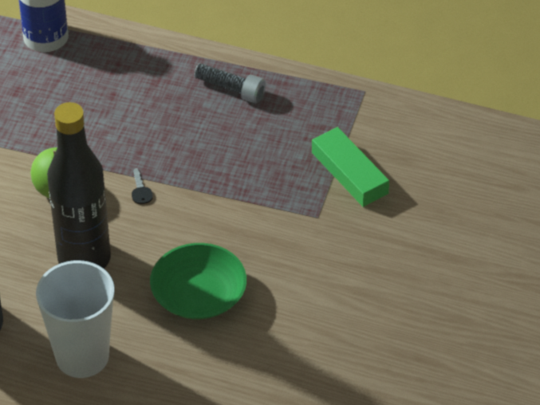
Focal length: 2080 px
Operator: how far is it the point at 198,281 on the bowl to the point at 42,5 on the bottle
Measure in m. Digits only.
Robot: 0.42
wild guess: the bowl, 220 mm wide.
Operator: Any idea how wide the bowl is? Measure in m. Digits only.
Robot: 0.1
